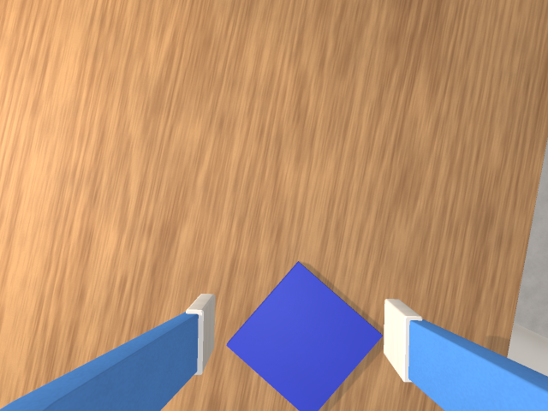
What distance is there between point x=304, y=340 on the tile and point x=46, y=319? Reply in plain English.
Approximately 20.1 cm.

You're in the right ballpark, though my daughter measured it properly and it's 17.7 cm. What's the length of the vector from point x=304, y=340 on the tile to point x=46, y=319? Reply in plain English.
It comes to 17.7 cm.

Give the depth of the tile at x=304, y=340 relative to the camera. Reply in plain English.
17.6 cm.

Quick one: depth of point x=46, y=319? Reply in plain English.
Depth: 18.3 cm.

